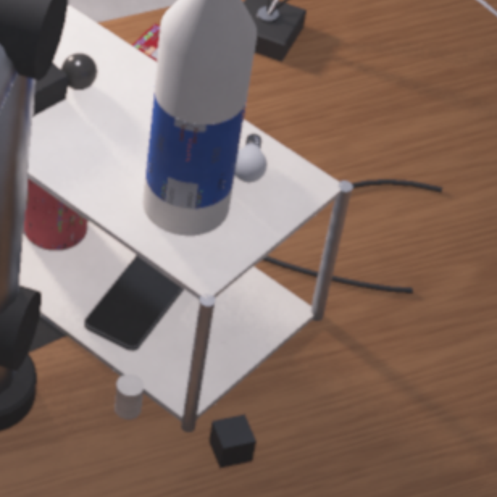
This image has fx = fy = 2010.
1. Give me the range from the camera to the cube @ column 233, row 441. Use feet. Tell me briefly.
Somewhere near 6.7 ft.
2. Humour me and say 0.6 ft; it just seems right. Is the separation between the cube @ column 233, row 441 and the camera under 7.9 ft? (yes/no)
Yes.
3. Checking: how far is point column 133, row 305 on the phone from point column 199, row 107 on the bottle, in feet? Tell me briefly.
About 1.2 ft, straight-line.
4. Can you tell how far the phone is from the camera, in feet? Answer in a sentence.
It's about 7.1 ft away.
